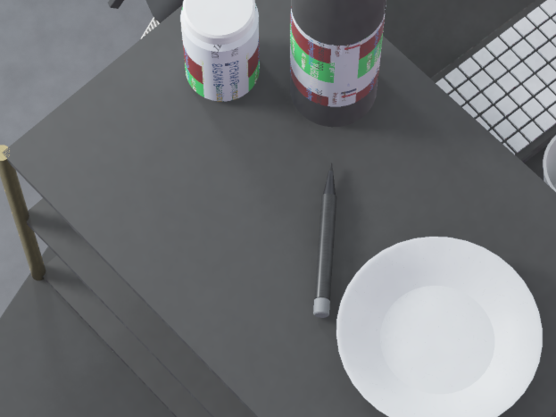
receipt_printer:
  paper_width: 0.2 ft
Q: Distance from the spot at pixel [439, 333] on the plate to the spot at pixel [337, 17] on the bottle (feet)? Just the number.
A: 0.9
